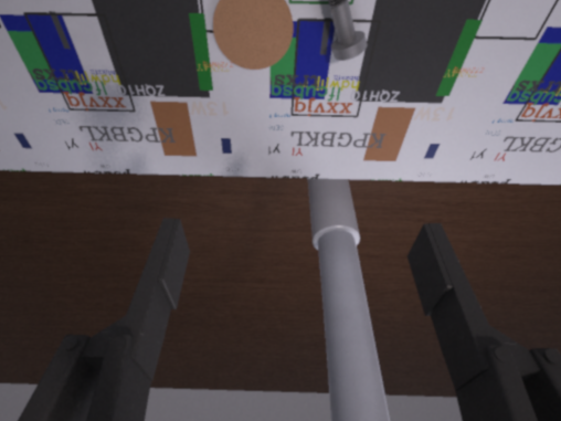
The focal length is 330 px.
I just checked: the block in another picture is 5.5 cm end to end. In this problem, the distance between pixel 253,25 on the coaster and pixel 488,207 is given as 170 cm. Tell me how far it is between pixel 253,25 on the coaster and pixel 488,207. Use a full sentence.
A straight line from pixel 253,25 on the coaster to pixel 488,207 would be 170 cm long.

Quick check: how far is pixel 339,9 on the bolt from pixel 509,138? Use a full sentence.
From pixel 339,9 on the bolt to pixel 509,138 it is 33.1 cm.

